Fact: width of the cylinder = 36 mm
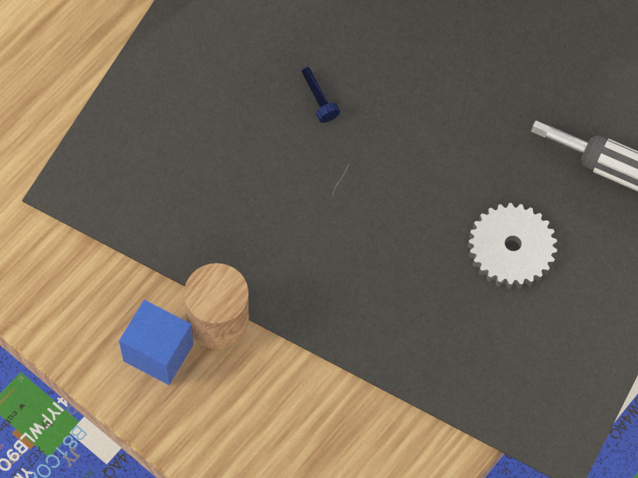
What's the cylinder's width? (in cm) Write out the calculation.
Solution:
Actual span ≈ 3.6 cm, as given
There's nothing to calculate: the width is 3.6 cm.
